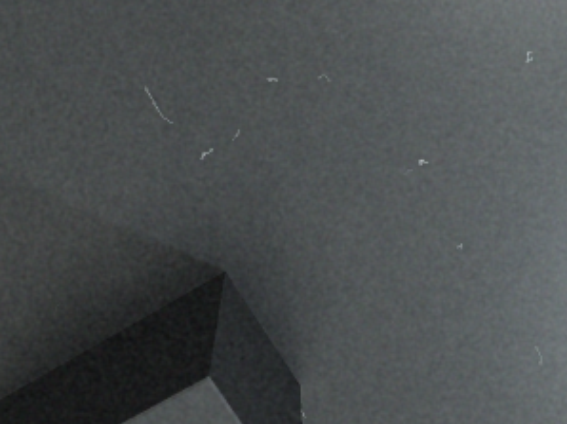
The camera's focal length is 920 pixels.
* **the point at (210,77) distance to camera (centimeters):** 30.5
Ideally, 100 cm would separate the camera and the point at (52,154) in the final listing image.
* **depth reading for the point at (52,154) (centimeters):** 31.1
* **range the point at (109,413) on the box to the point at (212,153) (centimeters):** 9.8
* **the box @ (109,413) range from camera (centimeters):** 25.8
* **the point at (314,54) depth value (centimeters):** 30.3
